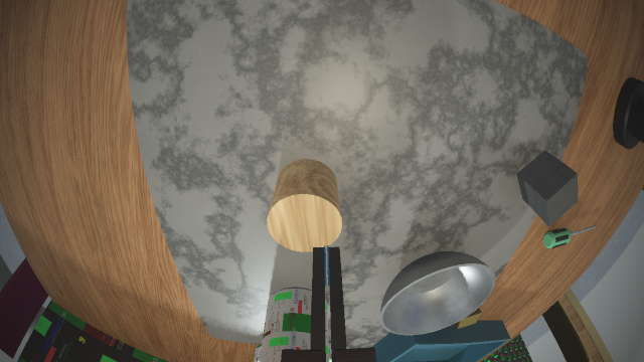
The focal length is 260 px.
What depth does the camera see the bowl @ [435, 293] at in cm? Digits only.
25.9

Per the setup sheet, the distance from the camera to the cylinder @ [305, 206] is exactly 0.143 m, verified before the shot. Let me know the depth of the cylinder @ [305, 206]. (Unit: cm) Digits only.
14.3

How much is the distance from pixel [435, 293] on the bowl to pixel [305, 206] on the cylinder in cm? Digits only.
20.5

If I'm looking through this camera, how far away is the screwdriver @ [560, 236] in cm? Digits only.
21

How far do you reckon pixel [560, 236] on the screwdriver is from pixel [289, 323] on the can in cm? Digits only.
31.7

